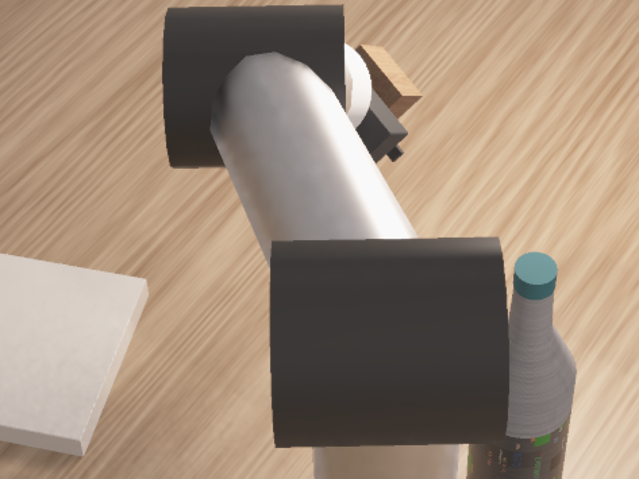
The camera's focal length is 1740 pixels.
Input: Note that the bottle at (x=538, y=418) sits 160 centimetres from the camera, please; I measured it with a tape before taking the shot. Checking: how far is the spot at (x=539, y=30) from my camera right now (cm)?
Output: 227.2 centimetres
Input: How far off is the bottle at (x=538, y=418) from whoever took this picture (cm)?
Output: 160 centimetres
